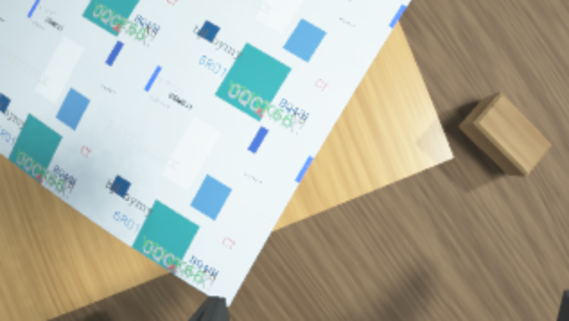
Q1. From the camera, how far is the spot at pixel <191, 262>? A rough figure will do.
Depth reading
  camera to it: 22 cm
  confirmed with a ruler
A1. That's given as 22 cm.

